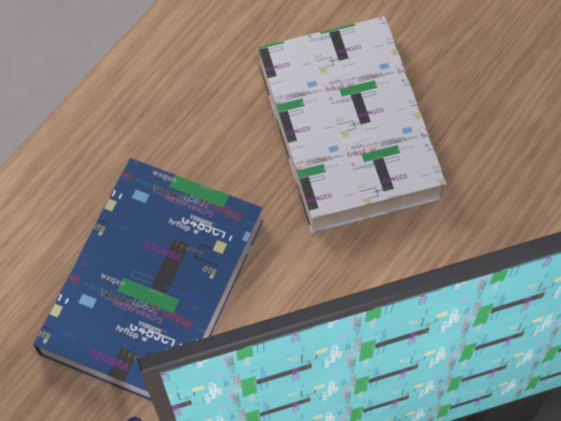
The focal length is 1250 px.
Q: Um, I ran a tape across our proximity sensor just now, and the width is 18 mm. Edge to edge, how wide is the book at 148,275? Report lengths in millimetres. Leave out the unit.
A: 137
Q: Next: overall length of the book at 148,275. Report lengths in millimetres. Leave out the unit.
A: 199
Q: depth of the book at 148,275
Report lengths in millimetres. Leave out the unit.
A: 1112
